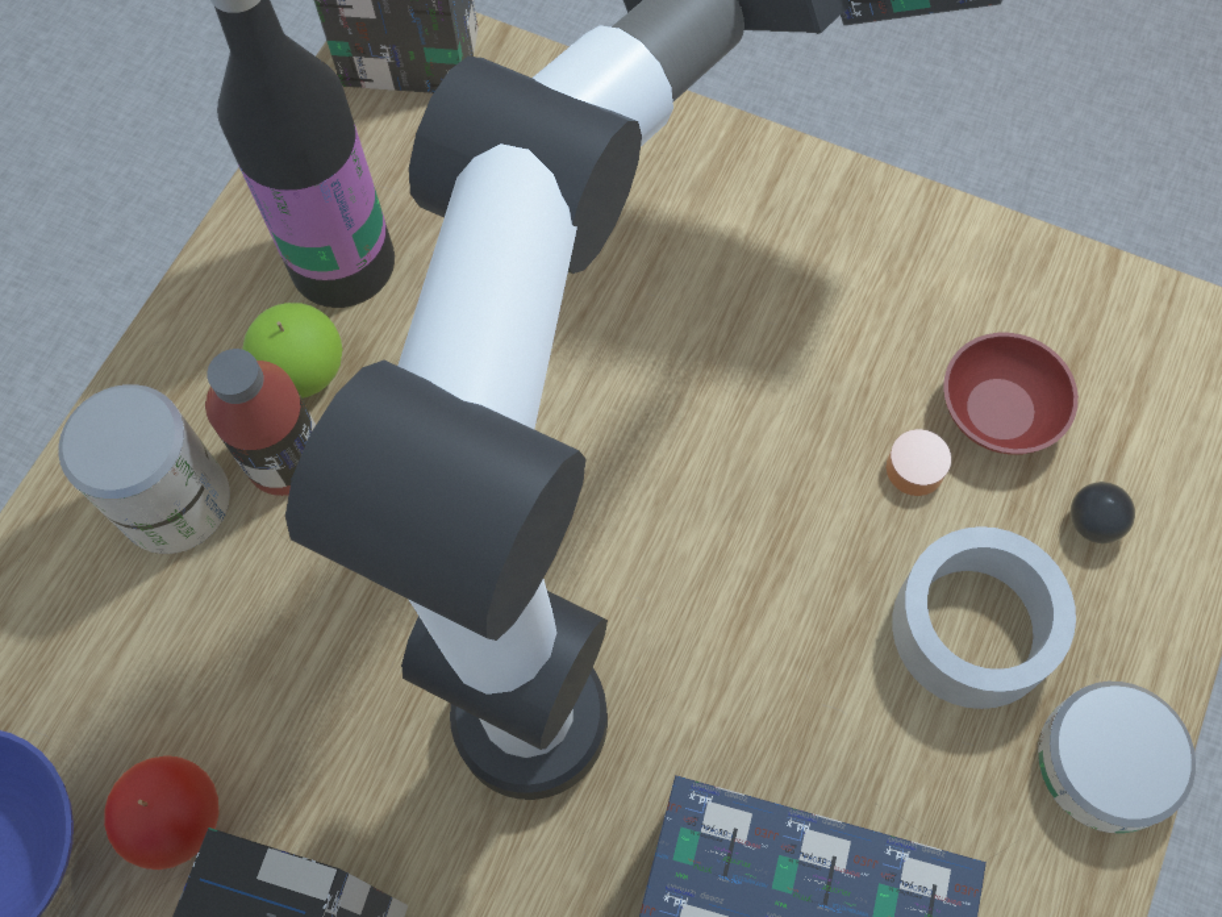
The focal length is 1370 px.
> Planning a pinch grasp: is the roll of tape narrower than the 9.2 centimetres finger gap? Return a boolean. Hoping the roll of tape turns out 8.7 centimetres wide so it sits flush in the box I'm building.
false
